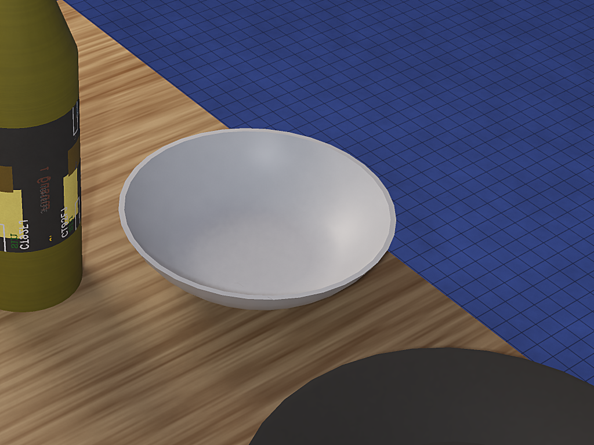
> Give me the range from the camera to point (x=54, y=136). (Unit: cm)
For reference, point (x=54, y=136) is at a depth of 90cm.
90
